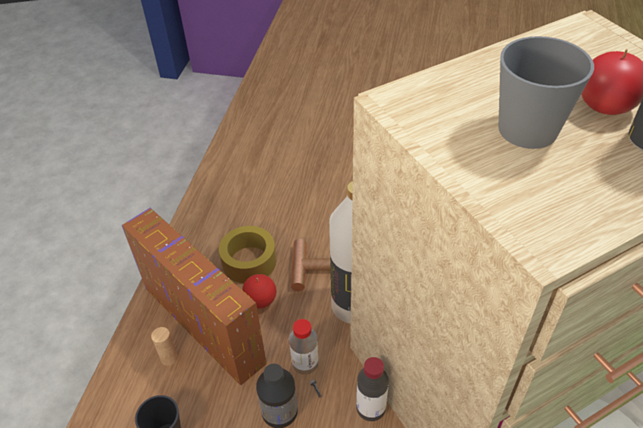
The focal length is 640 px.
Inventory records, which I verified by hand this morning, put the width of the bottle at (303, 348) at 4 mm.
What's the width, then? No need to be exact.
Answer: 4 mm can't be right. It looks like about 4cm.
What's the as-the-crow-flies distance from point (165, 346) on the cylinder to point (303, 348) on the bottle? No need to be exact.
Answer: roughly 24cm
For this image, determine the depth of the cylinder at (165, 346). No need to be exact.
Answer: roughly 108cm
